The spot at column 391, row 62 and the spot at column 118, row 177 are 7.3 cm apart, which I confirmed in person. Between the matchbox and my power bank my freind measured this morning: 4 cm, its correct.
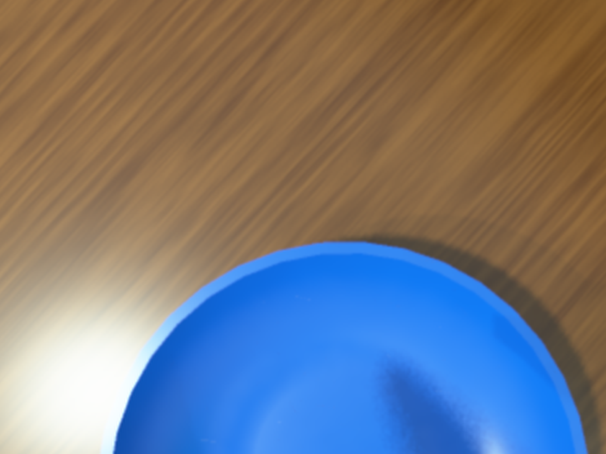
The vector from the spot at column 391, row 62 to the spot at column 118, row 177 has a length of 7.3 cm.
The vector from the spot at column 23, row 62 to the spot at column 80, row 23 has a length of 1.7 cm.
